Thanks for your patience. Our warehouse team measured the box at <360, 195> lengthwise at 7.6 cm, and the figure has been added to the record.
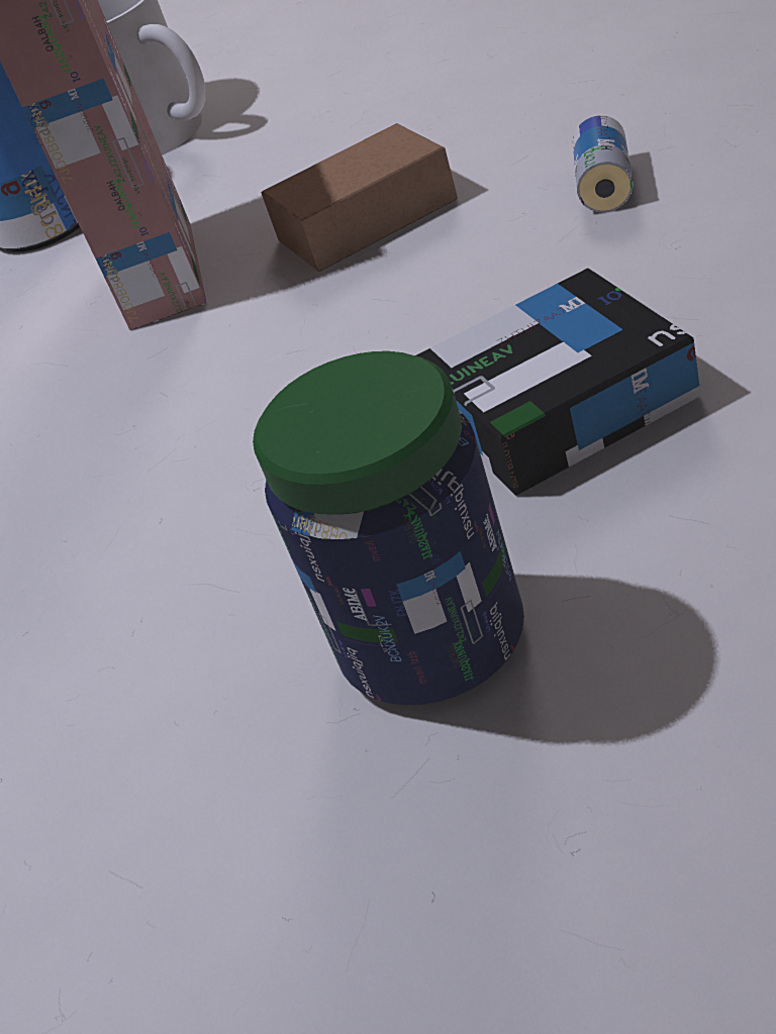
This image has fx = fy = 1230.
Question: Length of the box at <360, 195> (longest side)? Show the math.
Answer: Real size ≈ 7.6 cm (your figure)
There's nothing to calculate: the length is 7.6 cm.
